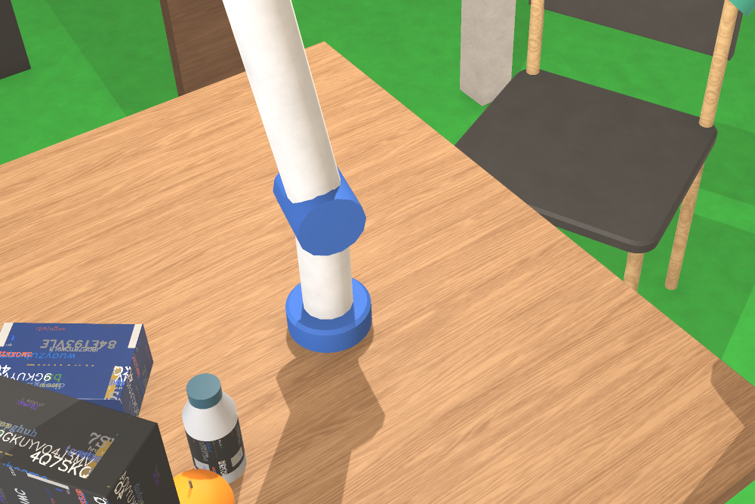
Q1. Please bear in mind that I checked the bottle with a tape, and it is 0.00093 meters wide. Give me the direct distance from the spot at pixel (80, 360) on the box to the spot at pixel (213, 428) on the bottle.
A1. About 0.18 meters.

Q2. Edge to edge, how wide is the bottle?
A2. That 0.00093 meters doesn't fit this picture. I'd estimate 0.047 meters.

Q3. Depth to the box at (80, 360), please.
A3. Around 1.027 meters.

